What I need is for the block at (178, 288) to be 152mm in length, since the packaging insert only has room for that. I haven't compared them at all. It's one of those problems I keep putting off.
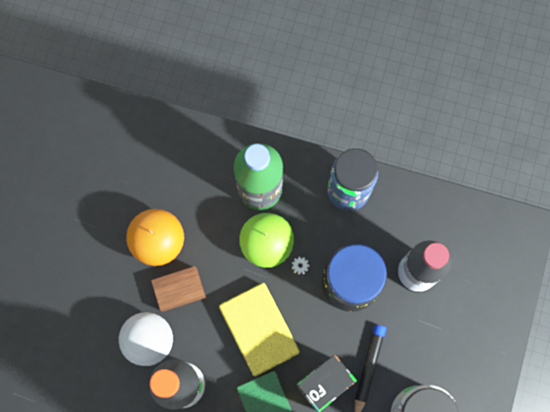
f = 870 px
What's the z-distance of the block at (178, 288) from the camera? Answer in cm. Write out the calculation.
Real span ≈ 6.3 cm
Opposite edges: (157, 296), (200, 282)
Span in pixels = √((200 − 157)² + (296 − 282)²) = 45 px
Depth = focal length × real span / span in pixels = 870 × 6.3 / 45 = 121.8 cm
